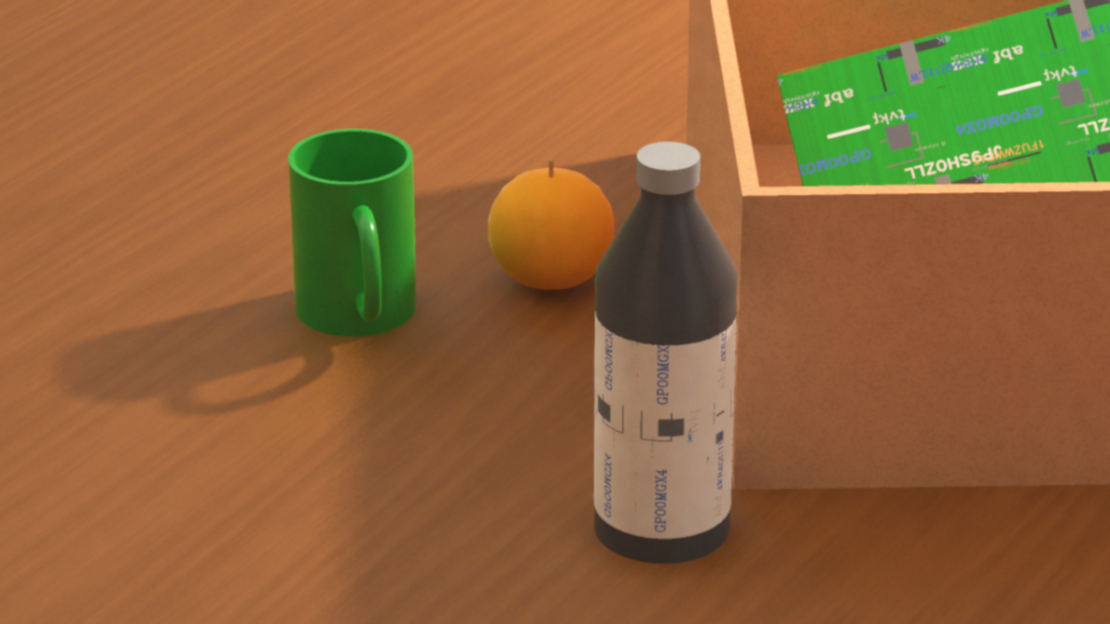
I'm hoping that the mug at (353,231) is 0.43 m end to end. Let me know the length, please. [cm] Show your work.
Depth ≈ 186.9 cm
Edge pixels: (349, 128), (355, 335)
Size in pixels = sqrt((355 - 349)^2 + (335 - 128)^2) = 207 px
Focal length ≈ 3350 px
Real size = depth * size in pixels / focal length = 186.9 * 207 / 3350 = 11.5 cm
